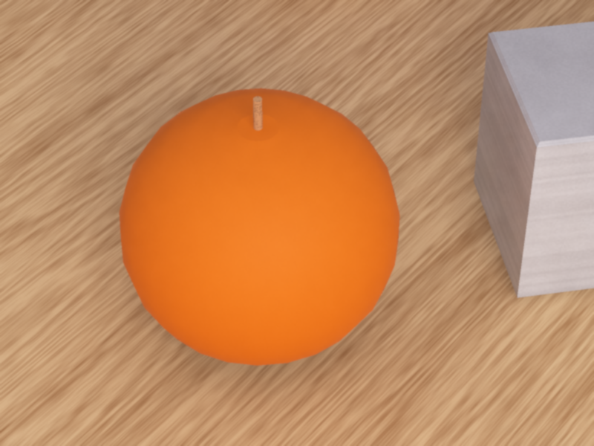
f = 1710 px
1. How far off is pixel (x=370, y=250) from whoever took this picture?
I'd say 47.8cm.
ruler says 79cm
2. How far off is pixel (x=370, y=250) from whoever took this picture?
It's 79cm away.
